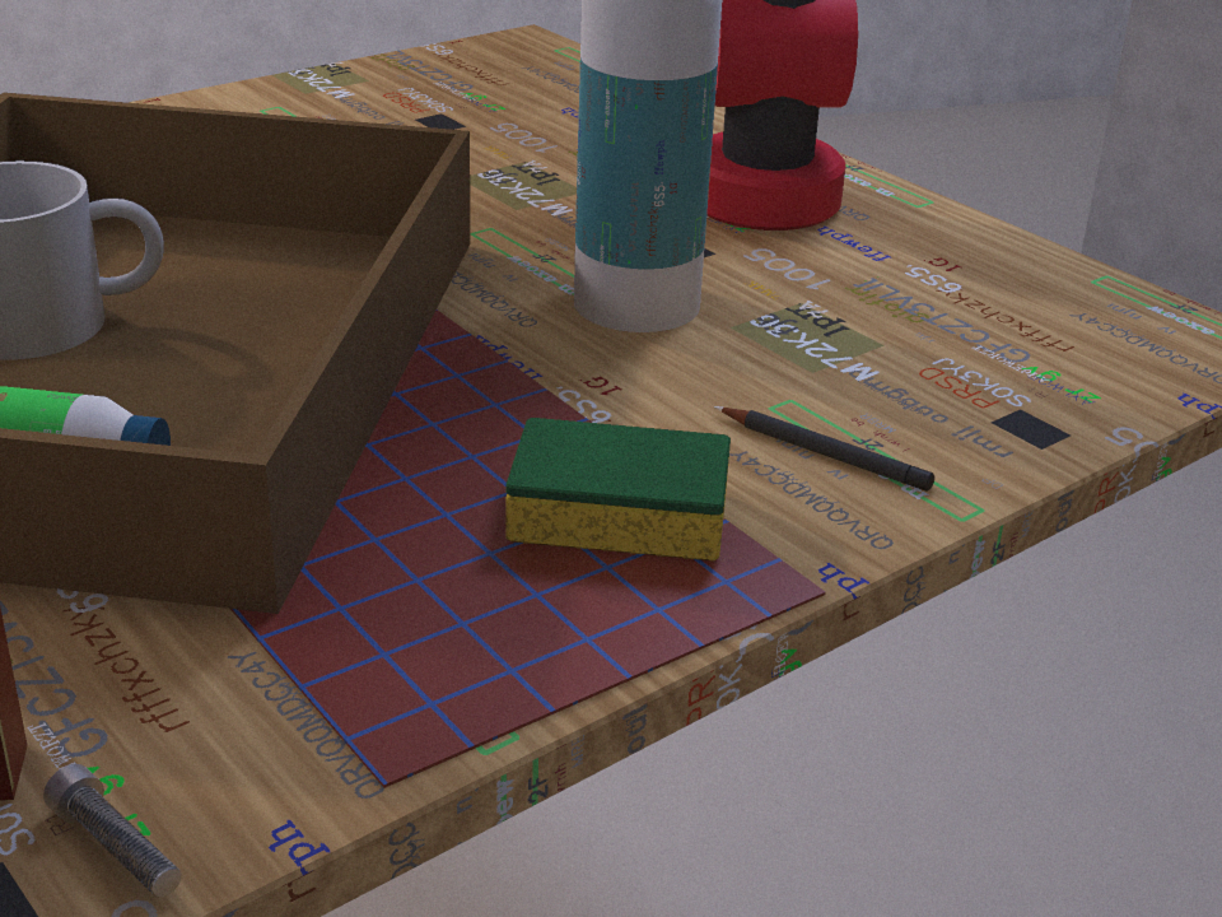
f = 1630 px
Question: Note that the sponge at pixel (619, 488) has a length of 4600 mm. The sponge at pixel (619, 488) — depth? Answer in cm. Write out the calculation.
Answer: 4600 mm can't be right, so I'll go by the picture.
True size ~ 9.9 cm
Edge pixels: (508, 477), (725, 498)
Apparent size = sqrt((725 - 508)**2 + (498 - 477)**2) = 218 px
Depth = focal length * true size / apparent size = 1630 * 9.9 / 218 = 74.0 cm
